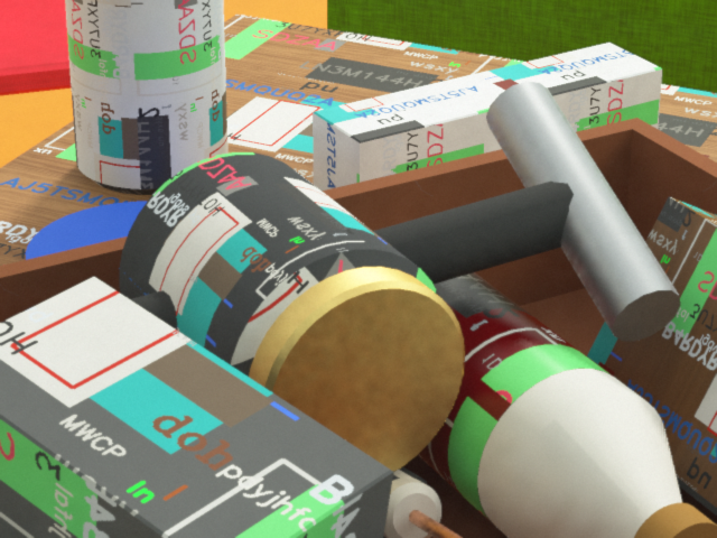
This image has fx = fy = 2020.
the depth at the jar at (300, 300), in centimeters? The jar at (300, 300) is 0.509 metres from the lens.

50.9

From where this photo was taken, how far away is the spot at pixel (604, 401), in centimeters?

52.8

